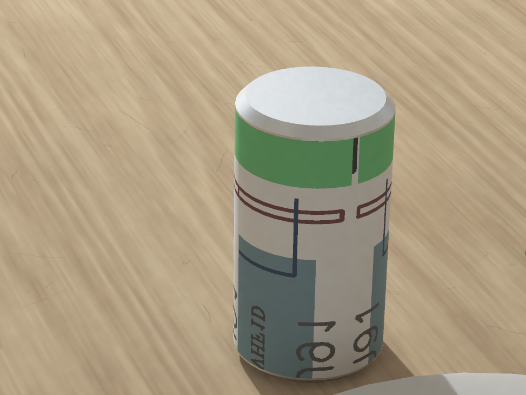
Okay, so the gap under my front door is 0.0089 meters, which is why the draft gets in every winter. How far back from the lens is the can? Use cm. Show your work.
Actual size ≈ 13.4 cm
Opposite edges: (312, 382), (315, 66)
Apparent size = √((315 - 312)² + (382 - 66)²) = 316 px
Focal length ≈ 1810 px
Depth = focal length × actual size / apparent size = 1810 × 13.4 / 316 = 76.8 cm
